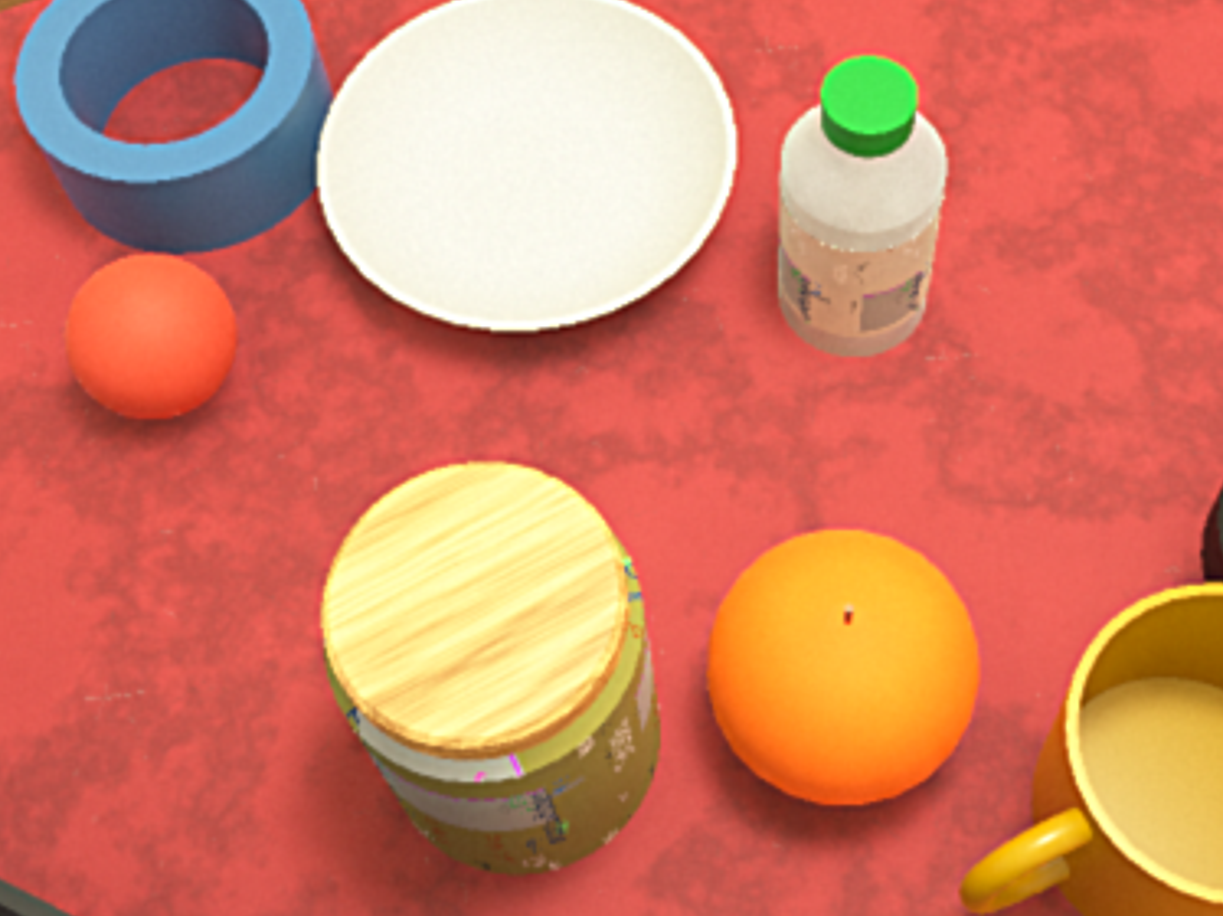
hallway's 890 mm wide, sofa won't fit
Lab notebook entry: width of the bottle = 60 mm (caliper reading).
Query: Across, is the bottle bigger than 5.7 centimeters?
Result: Yes
